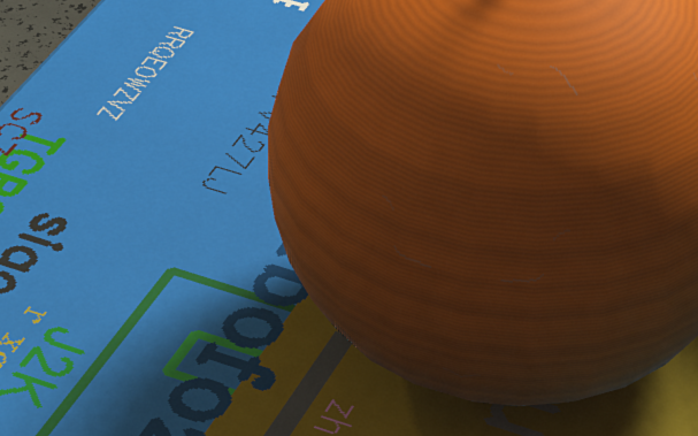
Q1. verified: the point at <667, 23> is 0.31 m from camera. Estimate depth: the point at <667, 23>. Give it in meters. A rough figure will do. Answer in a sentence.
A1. Along the camera's viewing axis, the point at <667, 23> is 0.31 m out.

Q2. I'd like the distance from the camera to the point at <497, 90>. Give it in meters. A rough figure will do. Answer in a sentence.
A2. The point at <497, 90> sits 0.3 m from the camera.

